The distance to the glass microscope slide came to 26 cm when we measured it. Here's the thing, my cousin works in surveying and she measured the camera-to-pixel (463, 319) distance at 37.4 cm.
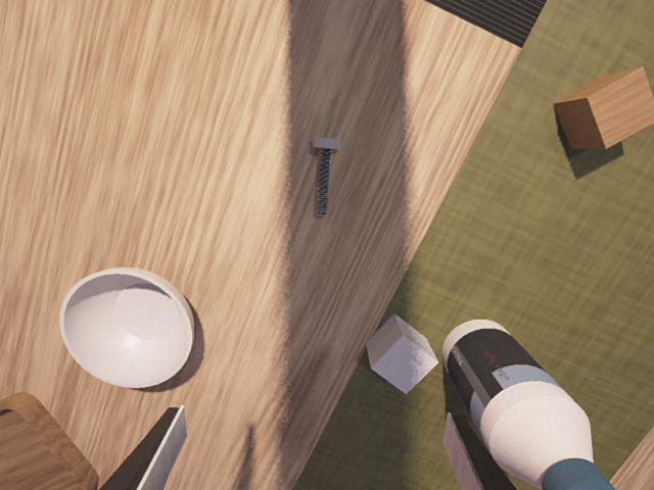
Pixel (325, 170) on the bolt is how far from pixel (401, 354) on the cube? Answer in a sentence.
In the real scene, pixel (401, 354) on the cube and pixel (325, 170) on the bolt are separated by 17.8 cm, point to point.
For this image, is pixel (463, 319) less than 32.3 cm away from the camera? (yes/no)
No.
